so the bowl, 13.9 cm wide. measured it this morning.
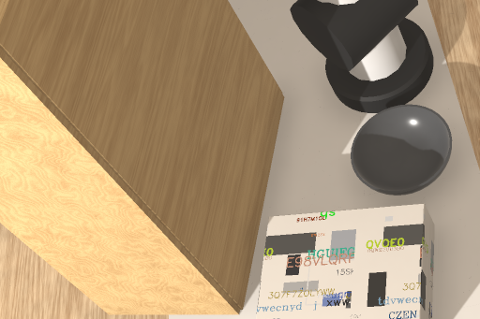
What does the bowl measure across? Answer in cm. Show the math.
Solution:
Actual size ≈ 13.9 cm (given)
So the width is 13.9 cm.
